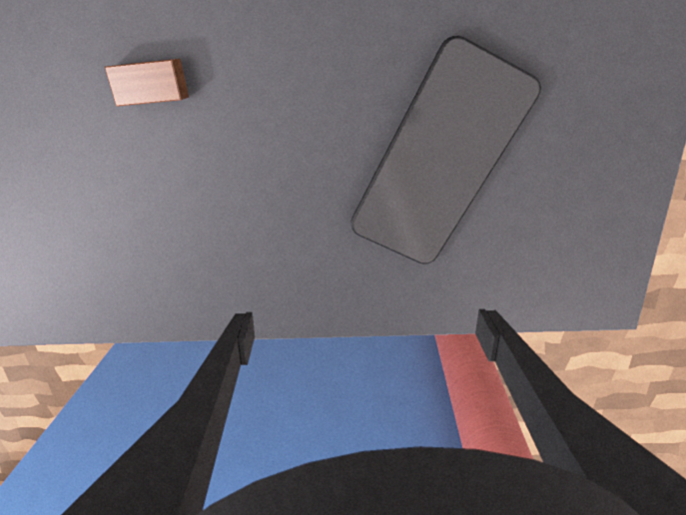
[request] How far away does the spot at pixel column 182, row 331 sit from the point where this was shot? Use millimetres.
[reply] 397 mm
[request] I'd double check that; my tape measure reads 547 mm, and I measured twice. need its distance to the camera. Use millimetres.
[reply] 547 mm
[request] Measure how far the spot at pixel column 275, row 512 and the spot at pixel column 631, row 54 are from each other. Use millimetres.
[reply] 476 mm
